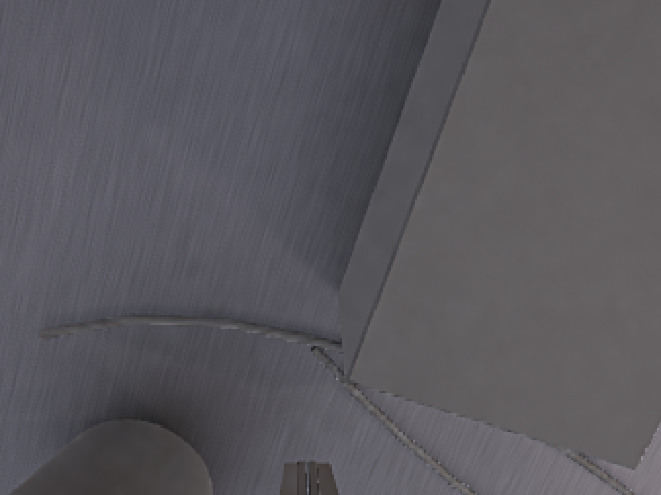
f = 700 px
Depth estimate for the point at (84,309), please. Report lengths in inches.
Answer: Approximately 9.8 inches
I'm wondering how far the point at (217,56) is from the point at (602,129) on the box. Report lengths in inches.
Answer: Approximately 4.9 inches
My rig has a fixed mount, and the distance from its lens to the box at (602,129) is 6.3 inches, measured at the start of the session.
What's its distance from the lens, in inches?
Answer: 6.3 inches
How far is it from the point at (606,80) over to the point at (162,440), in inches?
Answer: Approximately 7.2 inches
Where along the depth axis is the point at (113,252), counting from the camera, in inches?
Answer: Approximately 9.6 inches
